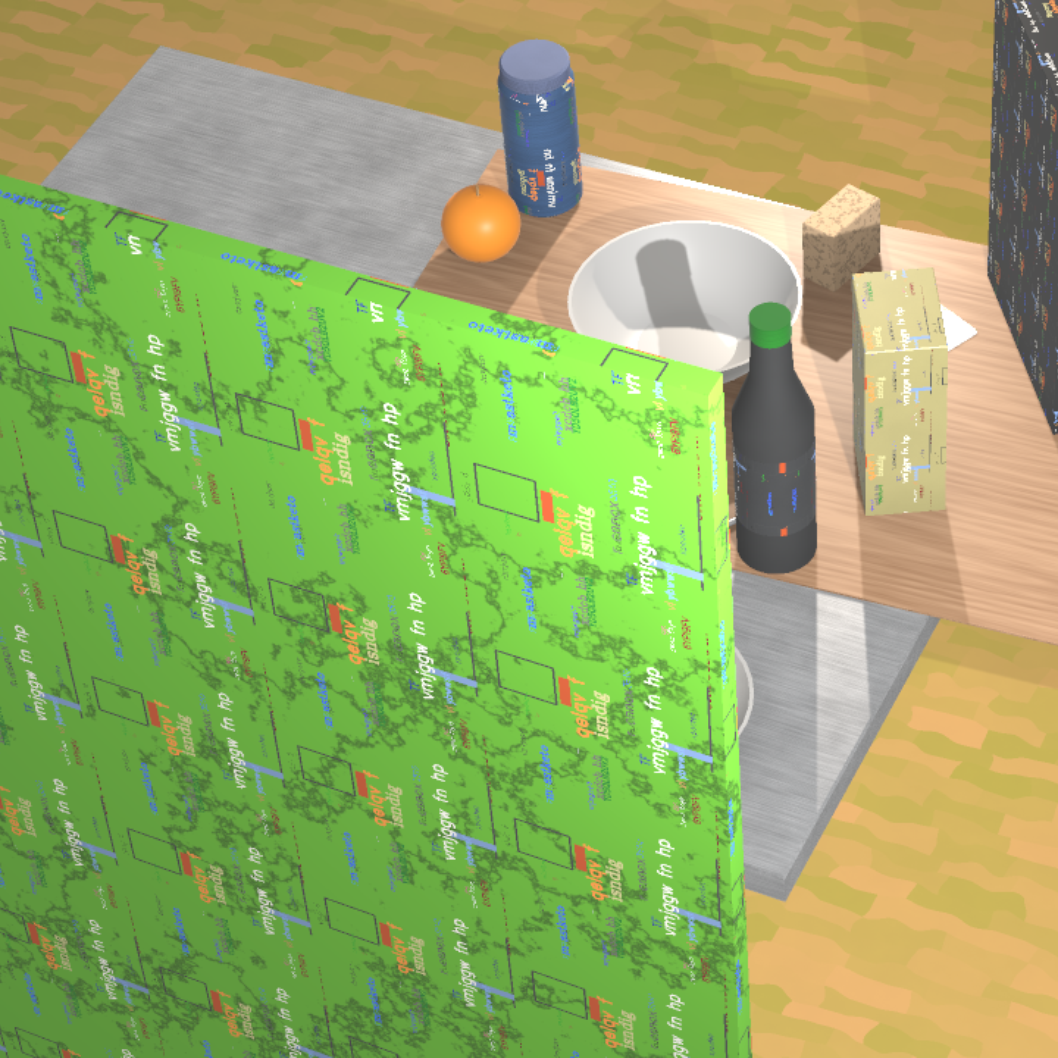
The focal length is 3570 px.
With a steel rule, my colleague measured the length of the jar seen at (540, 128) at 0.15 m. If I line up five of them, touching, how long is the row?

0.75 m.

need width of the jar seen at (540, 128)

Roughly 0.06 m.

